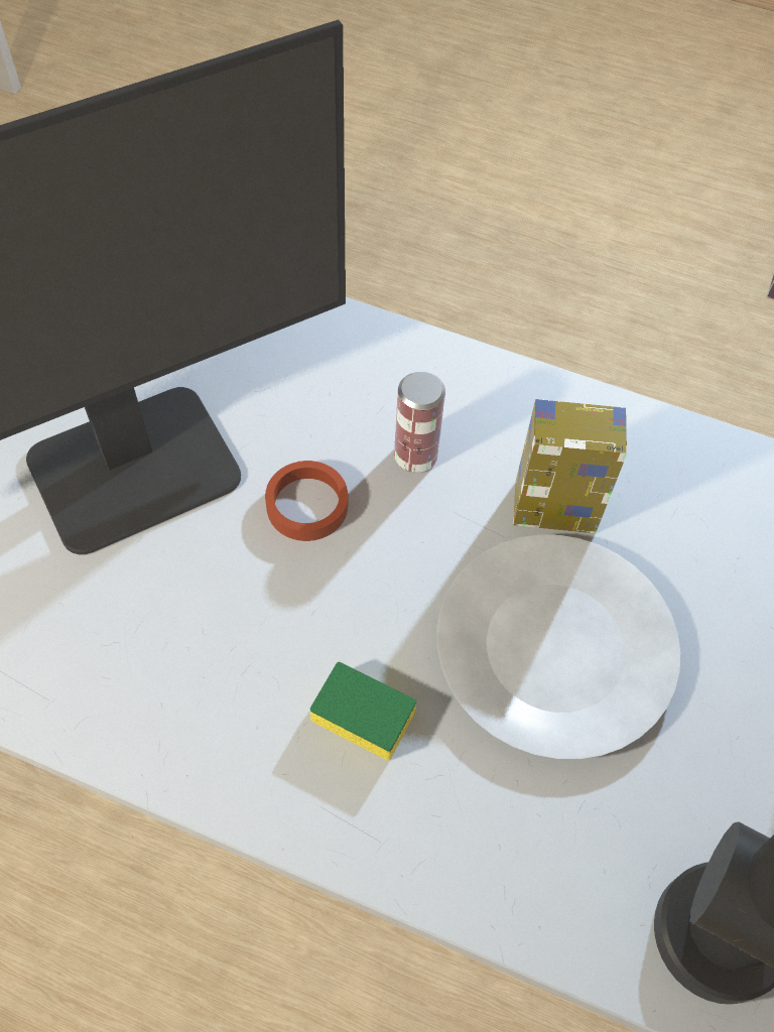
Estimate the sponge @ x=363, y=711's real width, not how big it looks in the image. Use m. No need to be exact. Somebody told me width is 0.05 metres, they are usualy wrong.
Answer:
0.07 metres
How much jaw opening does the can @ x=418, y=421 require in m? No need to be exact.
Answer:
0.05 metres
